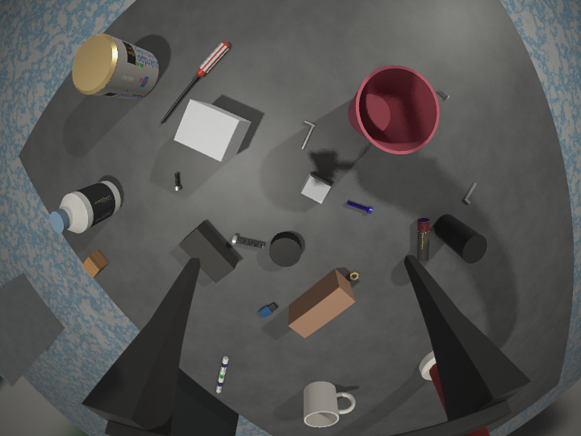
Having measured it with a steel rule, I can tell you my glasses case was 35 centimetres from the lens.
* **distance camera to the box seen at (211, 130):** 28 centimetres
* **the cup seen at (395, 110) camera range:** 31 centimetres
